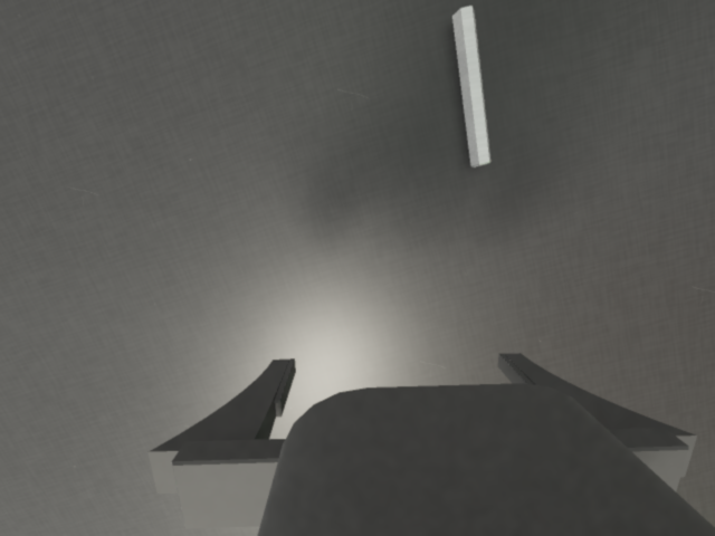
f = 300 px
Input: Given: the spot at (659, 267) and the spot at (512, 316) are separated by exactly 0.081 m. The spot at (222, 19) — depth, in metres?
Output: 0.142 meters
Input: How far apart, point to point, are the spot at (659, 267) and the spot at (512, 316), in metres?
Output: 0.081 meters
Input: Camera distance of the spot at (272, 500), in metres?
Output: 0.041 meters
